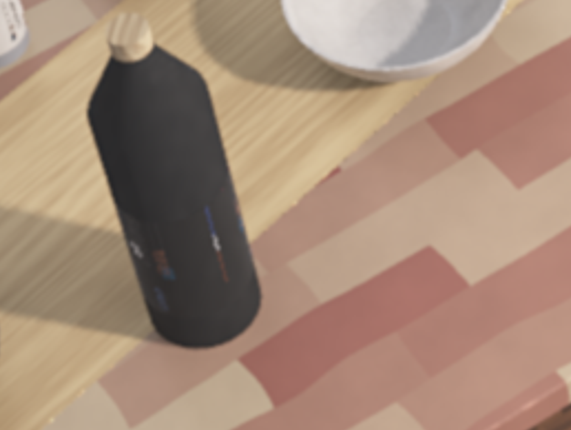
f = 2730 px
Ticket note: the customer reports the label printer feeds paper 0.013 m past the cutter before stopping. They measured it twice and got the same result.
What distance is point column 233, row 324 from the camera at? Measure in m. It's 2.1 m away.
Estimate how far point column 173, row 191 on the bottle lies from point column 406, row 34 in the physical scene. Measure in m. Somewhere around 0.4 m.
